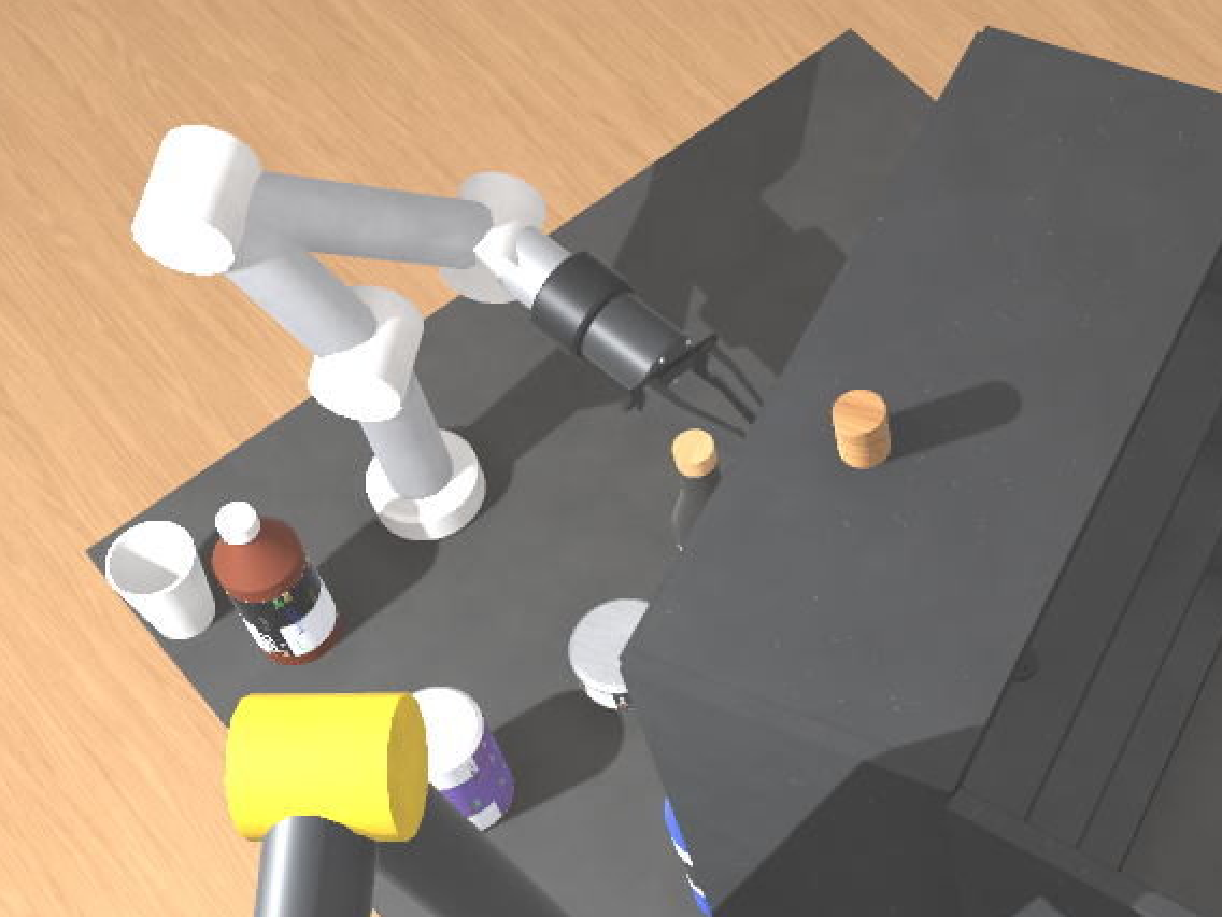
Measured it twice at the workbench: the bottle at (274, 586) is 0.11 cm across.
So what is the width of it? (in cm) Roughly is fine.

About 6 cm, going by the photo. Is 0.11 cm a typo?

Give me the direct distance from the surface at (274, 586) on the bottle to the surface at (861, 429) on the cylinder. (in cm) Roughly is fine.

71 cm.

